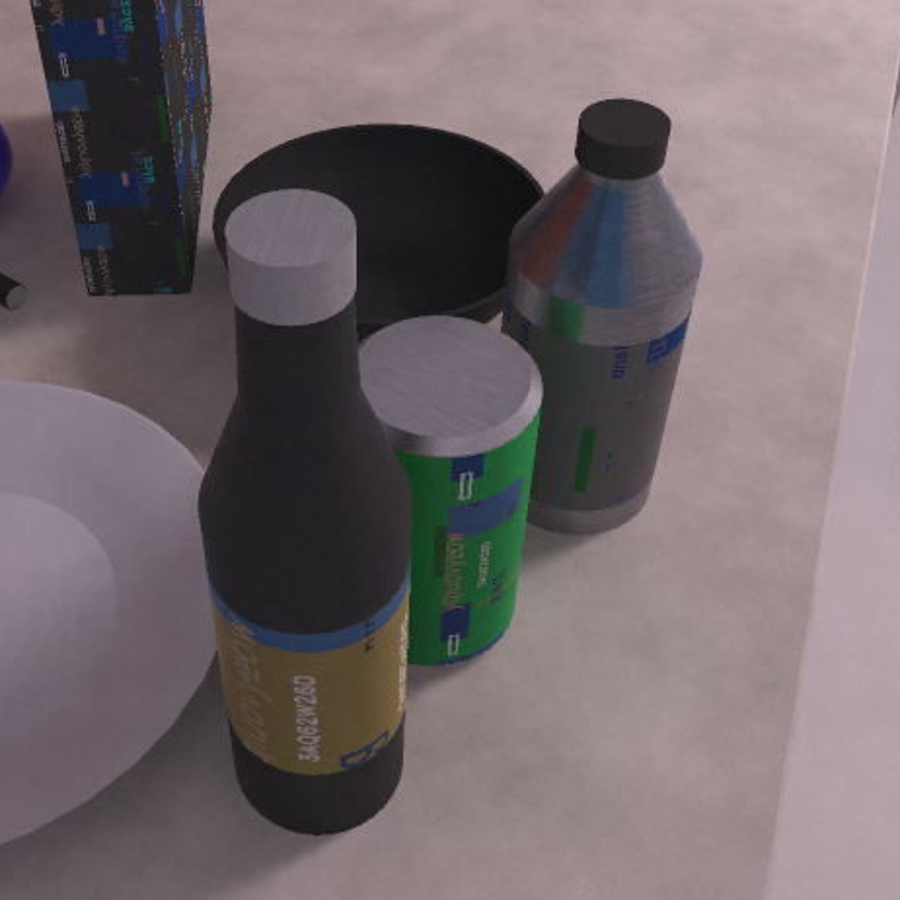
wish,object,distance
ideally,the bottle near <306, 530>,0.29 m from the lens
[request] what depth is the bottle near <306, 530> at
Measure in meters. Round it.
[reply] 0.32
